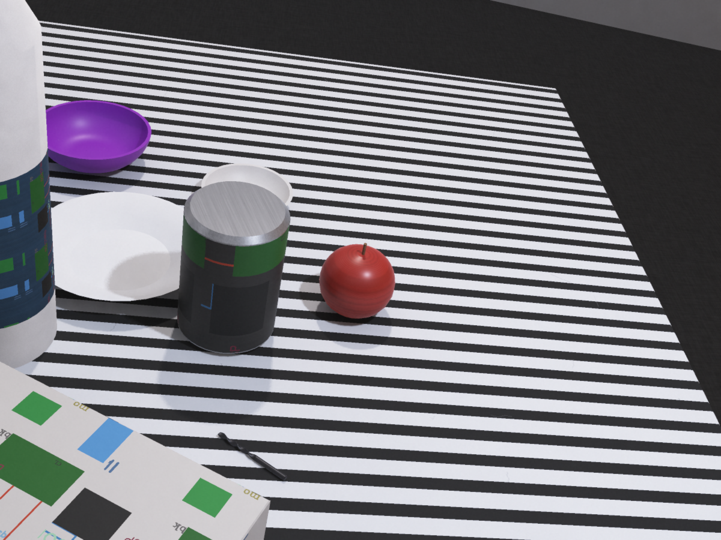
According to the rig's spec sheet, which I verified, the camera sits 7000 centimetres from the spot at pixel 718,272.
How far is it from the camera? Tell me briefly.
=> Roughly 234.3 centimetres. The 7000 centimetres figure must have the wrong number or unit.
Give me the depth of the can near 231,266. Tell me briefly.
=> I'd estimate 60.7 centimetres.
